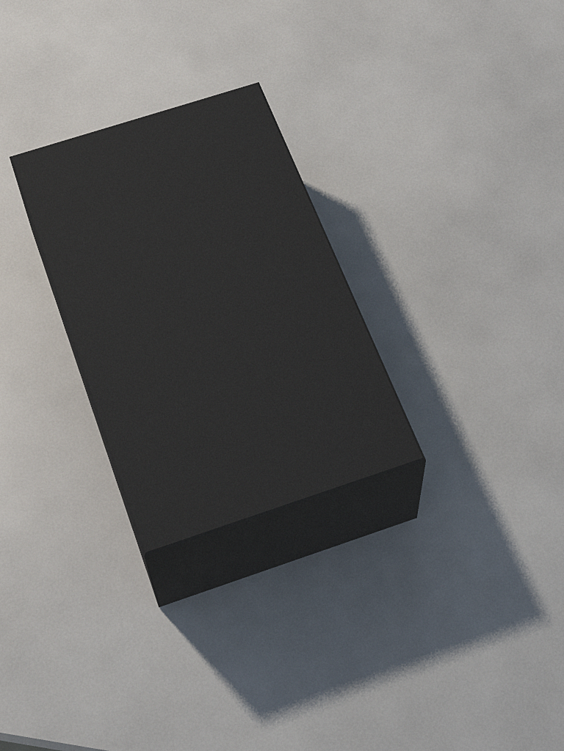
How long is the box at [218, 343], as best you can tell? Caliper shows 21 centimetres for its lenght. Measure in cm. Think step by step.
Real size ≈ 21.0 cm, as given
There's nothing to calculate: the length is 21.0 cm.
